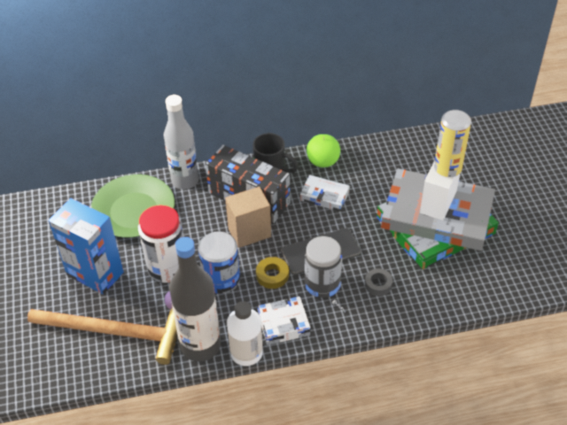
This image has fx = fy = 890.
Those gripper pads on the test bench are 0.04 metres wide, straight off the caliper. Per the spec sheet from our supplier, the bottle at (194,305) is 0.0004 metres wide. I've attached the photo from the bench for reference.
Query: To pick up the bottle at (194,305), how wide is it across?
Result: About 0.07 metres, going by the photo. Is 0.0004 metres a typo?
